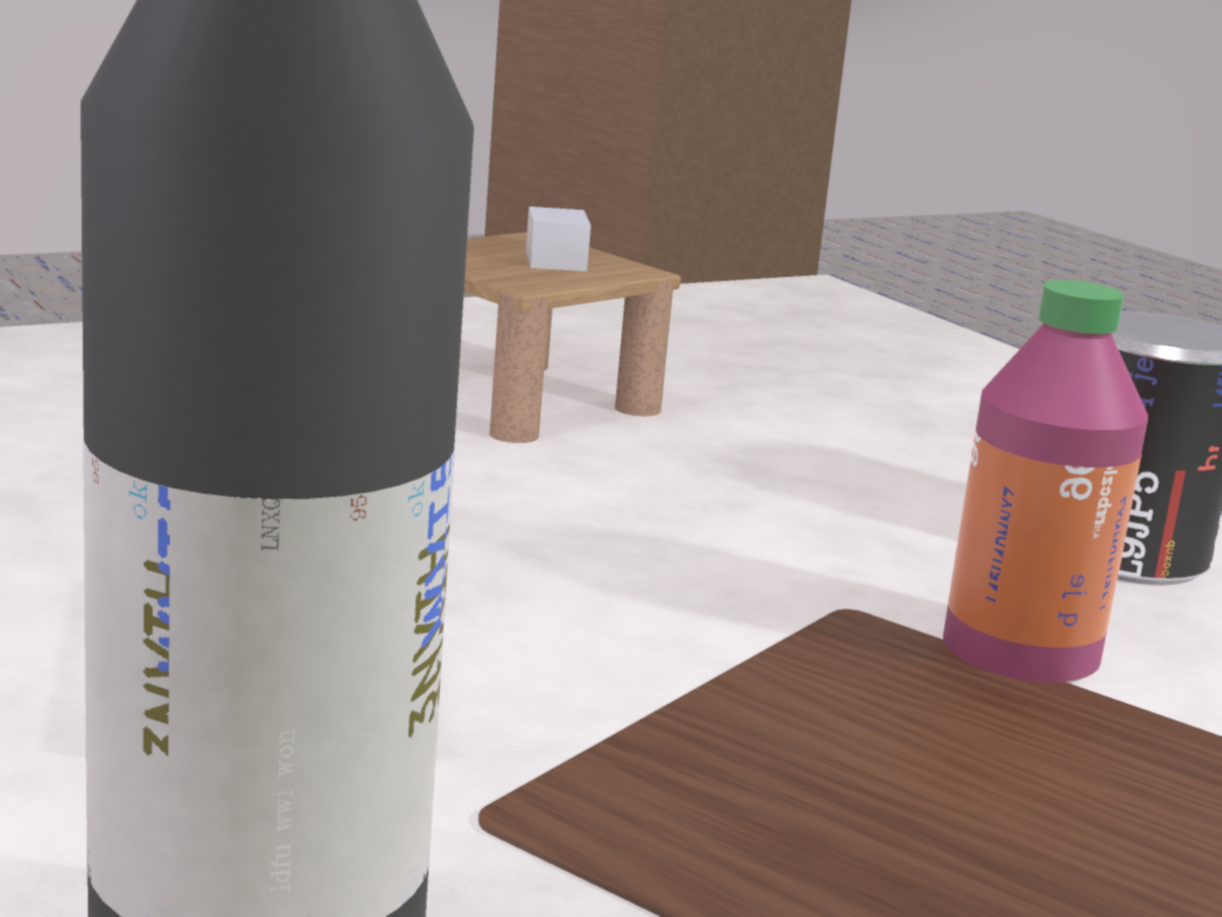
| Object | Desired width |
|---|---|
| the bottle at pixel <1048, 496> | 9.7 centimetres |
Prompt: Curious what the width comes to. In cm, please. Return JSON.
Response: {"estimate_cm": 6.2}

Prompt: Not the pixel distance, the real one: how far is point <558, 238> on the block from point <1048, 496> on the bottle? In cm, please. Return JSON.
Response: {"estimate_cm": 36.4}

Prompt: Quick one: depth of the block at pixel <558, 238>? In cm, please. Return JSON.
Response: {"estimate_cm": 96.4}

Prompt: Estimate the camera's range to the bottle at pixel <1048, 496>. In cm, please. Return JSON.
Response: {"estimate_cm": 68.3}

